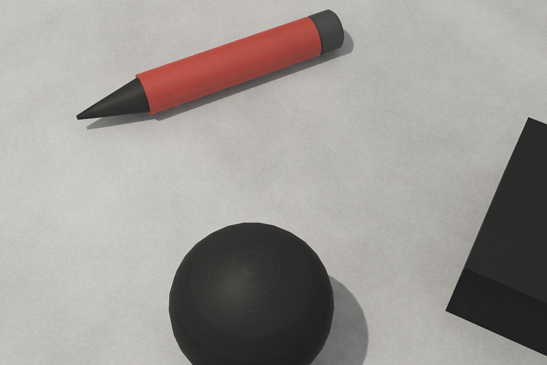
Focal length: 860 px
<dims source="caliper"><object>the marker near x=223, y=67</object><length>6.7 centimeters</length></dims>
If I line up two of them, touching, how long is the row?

13.4 centimeters

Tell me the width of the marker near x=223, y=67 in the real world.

1 centimeter

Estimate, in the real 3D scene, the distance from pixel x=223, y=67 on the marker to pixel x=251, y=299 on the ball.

7.3 centimeters

